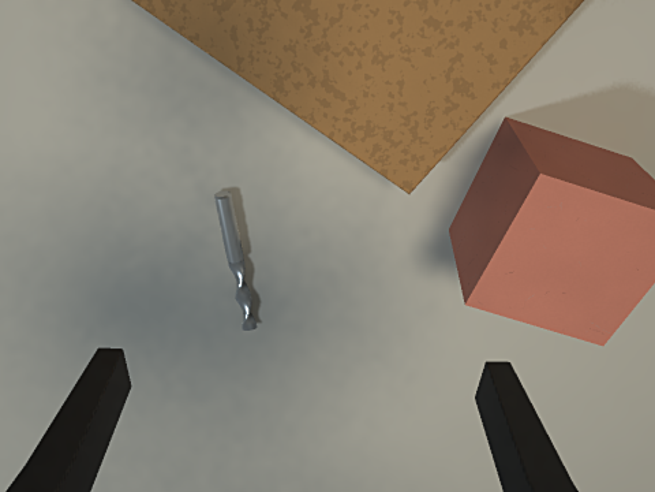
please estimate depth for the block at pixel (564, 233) 184 millimetres.
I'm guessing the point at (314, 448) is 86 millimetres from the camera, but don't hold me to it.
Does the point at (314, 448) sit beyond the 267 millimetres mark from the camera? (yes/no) Yes.
